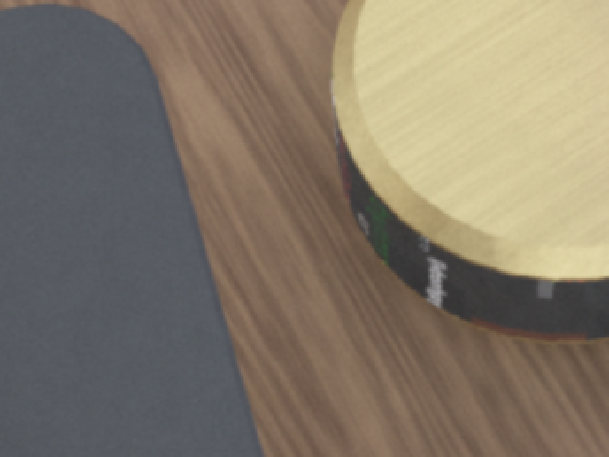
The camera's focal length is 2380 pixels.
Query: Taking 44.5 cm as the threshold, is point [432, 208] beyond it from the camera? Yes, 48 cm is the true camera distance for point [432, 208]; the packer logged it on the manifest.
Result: yes
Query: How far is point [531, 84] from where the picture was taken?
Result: Depth: 49.2 cm.
